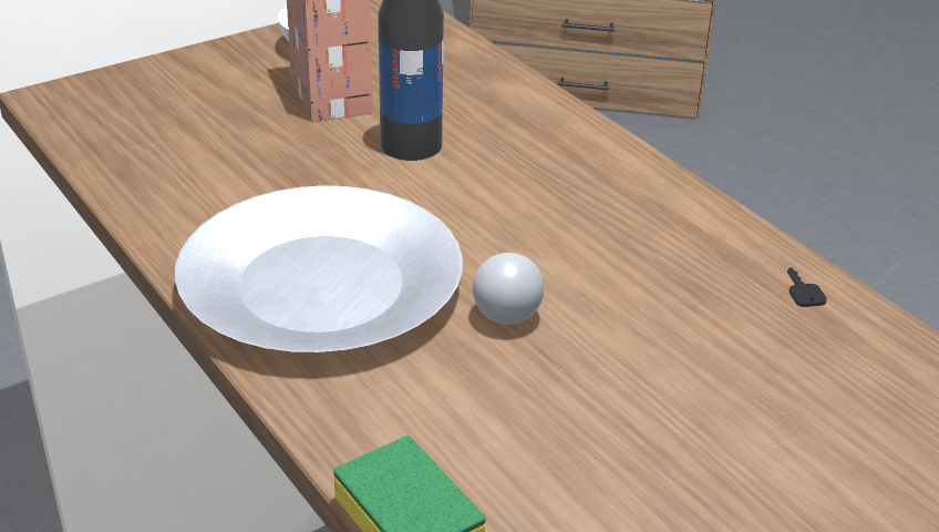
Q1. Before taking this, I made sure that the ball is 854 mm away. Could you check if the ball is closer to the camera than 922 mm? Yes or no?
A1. Yes.

